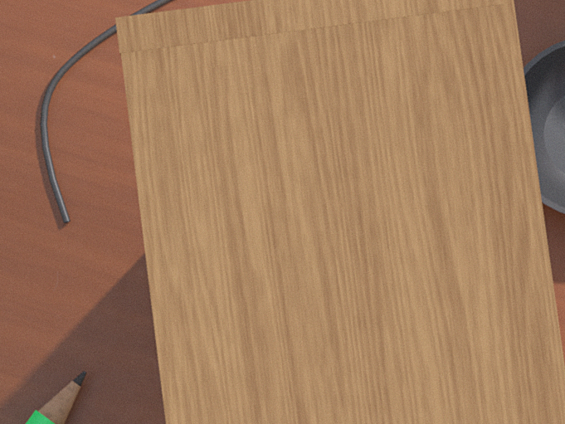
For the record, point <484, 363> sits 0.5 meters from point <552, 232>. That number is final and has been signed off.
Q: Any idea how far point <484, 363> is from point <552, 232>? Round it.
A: Straight line: 0.5 meters.
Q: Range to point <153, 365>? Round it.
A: 1.6 meters from the camera.
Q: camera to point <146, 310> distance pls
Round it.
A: 1.6 meters from the camera.
